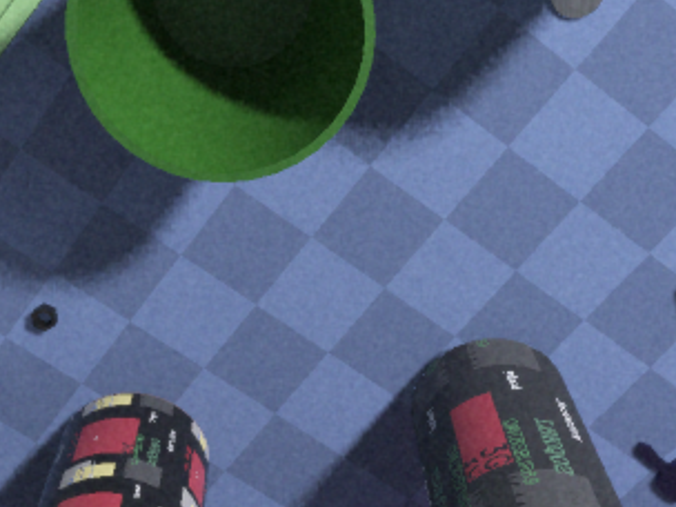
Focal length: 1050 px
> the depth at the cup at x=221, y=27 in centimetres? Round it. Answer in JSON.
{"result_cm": 39}
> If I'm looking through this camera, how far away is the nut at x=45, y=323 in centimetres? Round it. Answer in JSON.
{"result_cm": 43}
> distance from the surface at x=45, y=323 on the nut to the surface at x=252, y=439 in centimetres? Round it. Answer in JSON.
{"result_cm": 10}
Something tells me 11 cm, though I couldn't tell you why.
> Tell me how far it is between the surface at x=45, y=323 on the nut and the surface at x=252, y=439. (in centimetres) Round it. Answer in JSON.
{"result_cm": 10}
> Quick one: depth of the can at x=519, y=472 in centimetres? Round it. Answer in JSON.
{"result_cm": 36}
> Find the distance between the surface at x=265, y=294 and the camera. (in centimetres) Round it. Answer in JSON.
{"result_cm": 43}
